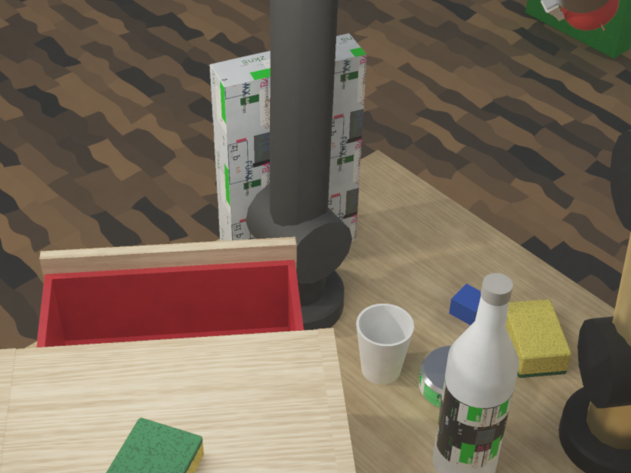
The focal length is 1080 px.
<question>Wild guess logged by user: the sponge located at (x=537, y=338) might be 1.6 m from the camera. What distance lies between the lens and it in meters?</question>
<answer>1.376 m.</answer>
